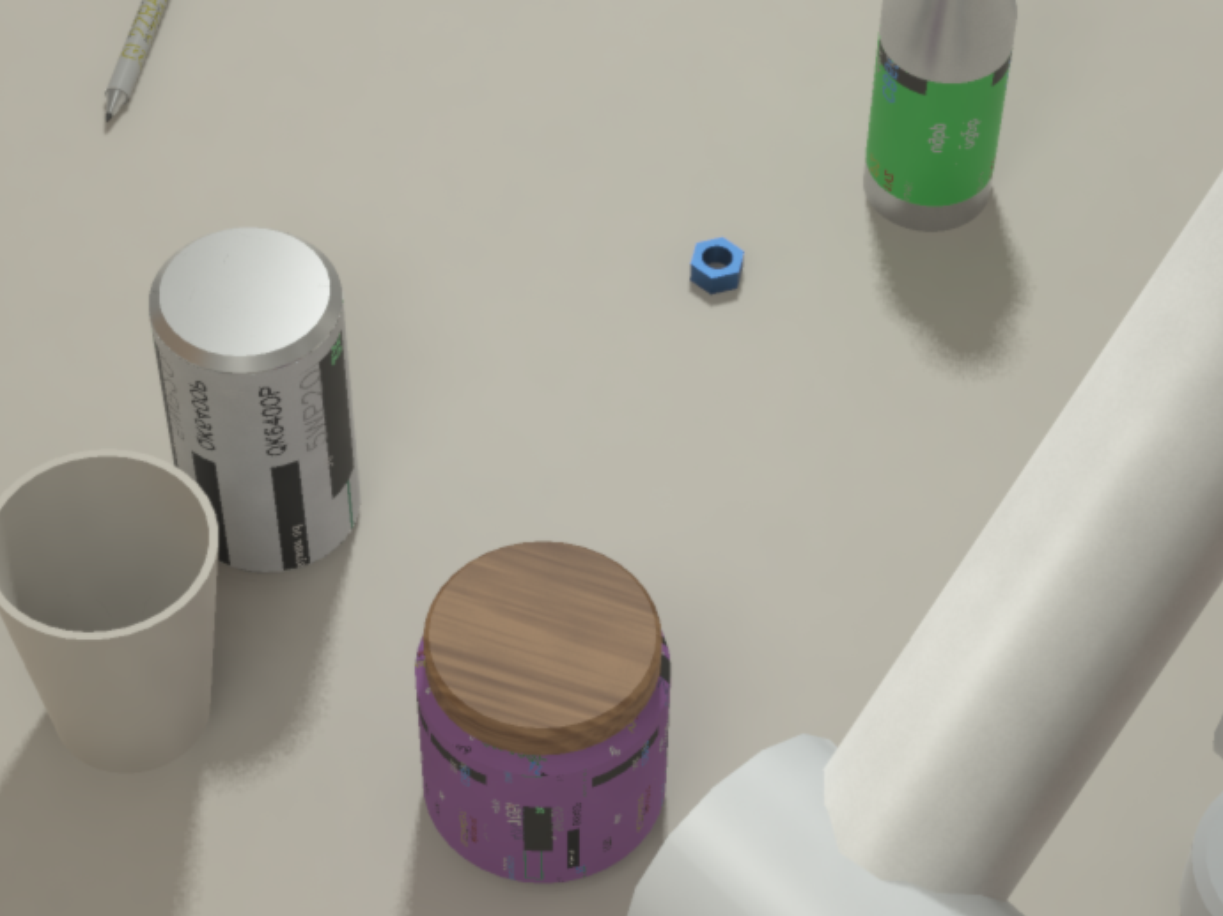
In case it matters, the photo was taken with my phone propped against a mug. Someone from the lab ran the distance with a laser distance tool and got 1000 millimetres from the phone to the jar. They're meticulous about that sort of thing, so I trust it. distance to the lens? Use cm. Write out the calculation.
Depth ≈ 100.0 cm (from the question)
So the depth is 100.0 cm.
